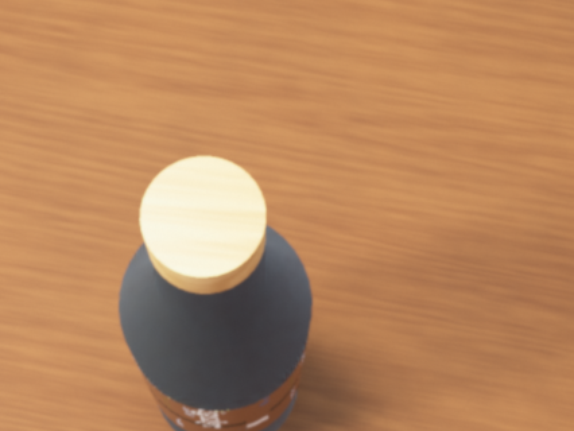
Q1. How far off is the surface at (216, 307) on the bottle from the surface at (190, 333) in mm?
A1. 26mm

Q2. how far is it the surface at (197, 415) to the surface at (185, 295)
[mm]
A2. 107mm

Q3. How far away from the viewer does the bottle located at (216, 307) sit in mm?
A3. 330mm

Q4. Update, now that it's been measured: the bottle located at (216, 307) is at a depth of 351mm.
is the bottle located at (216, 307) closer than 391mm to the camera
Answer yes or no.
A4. yes

